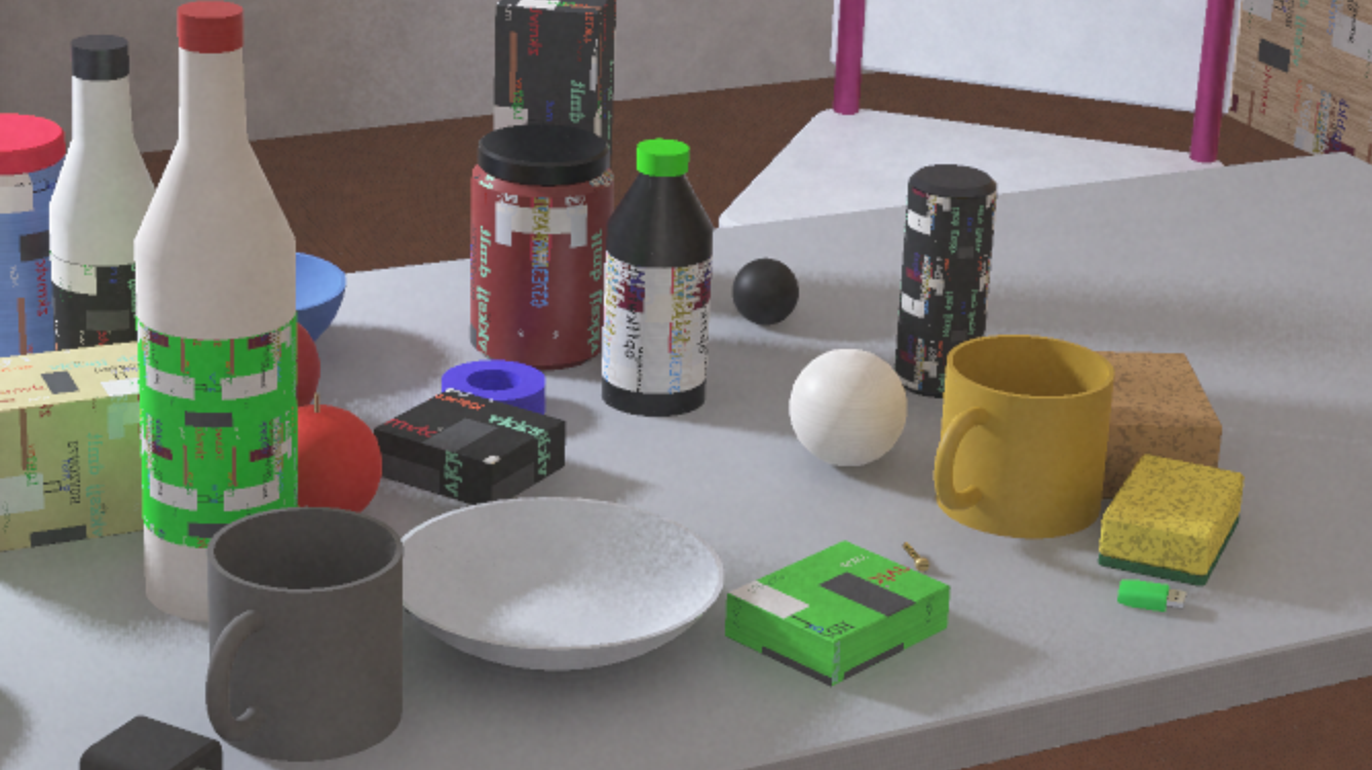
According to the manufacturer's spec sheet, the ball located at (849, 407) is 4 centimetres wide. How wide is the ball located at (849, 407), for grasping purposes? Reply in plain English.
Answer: Width-wise, the ball located at (849, 407) comes in at 4 centimetres.
